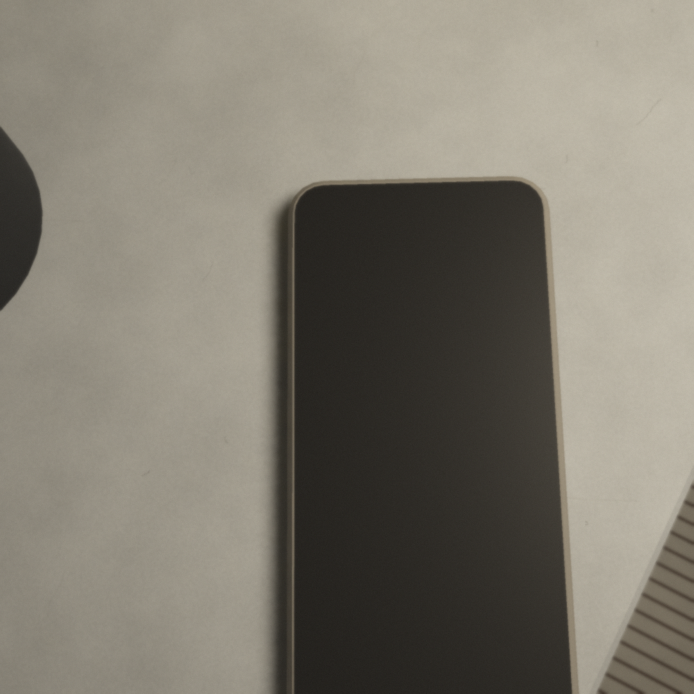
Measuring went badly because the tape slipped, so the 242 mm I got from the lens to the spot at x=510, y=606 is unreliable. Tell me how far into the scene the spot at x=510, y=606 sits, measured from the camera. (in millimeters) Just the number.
275
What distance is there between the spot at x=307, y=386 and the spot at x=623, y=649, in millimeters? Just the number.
957
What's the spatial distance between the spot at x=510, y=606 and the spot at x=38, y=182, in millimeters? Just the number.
182
